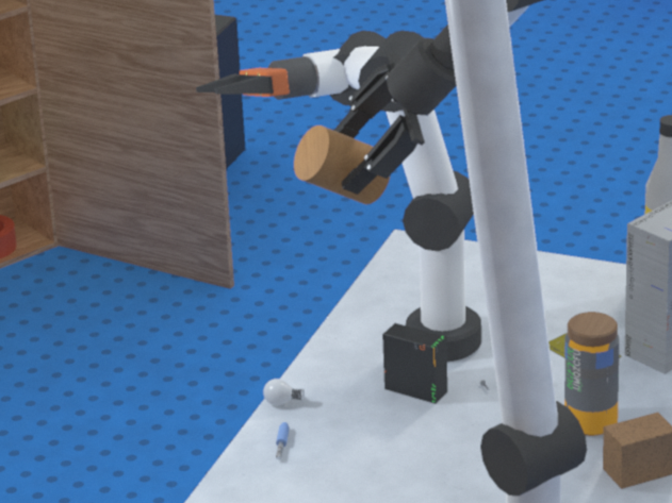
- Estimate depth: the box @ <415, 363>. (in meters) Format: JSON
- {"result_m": 2.66}
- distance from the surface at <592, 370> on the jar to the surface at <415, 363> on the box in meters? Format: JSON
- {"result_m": 0.22}
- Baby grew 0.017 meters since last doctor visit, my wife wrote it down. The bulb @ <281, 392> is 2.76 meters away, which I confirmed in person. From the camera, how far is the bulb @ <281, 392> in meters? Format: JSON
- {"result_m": 2.76}
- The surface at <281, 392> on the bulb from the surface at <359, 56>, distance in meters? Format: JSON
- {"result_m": 0.43}
